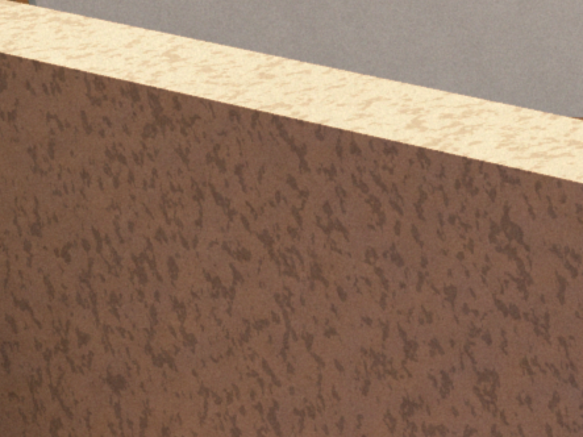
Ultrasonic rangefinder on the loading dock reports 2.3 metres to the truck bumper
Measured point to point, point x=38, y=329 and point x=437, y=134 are 0.087 metres apart.
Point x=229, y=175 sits 0.545 metres from the camera.
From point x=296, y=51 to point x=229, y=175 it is 3.791 metres.
